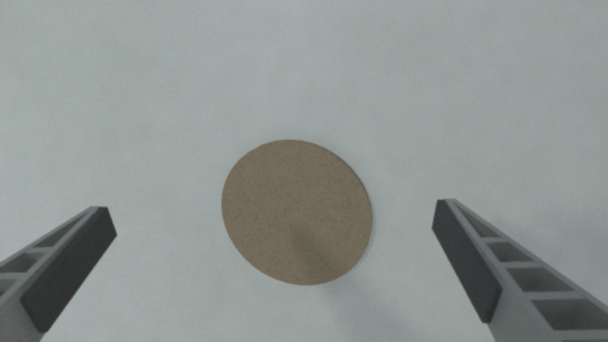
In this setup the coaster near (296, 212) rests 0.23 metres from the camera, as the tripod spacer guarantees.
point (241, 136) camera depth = 0.23 metres
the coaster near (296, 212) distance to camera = 0.23 metres
